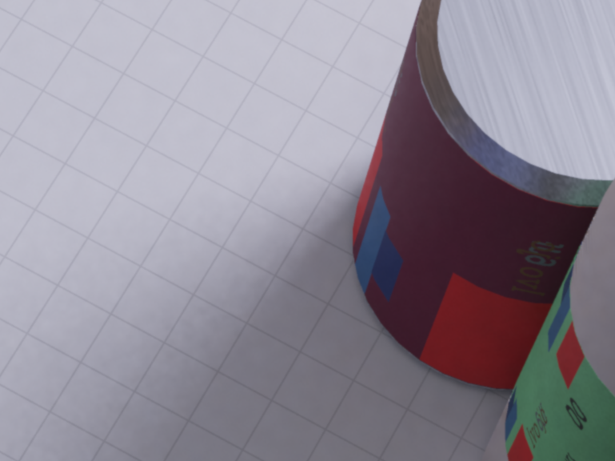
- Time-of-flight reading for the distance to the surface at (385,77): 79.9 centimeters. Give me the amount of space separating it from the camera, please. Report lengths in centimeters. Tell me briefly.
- In camera coordinates, the surface at (385,77) has a depth of 79.9 centimeters.
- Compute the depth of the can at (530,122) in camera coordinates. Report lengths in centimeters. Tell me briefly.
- The distance between the lens and the can at (530,122) is 67.2 centimeters.
